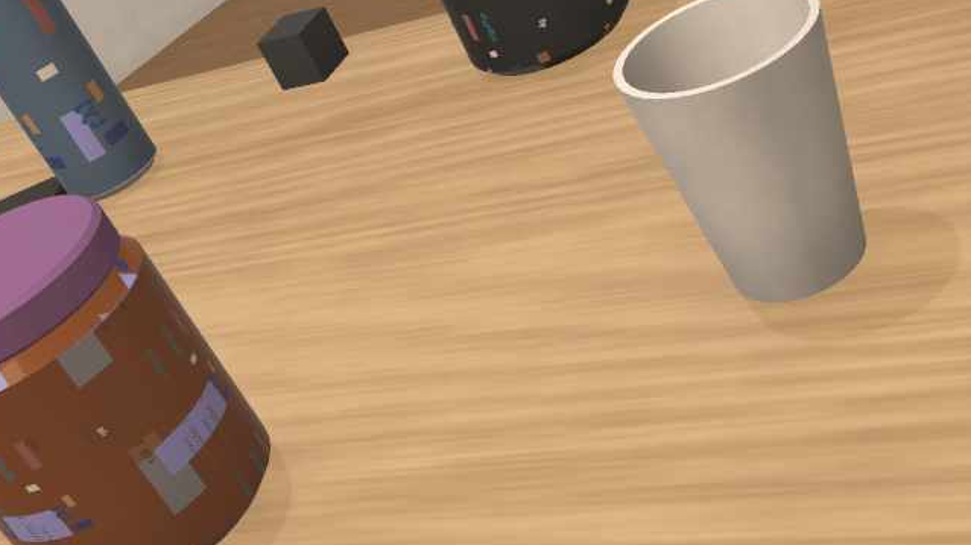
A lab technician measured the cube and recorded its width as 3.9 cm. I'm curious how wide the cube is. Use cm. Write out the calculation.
Physical span ≈ 3.9 cm, as given
There's nothing to calculate: the width is 3.9 cm.
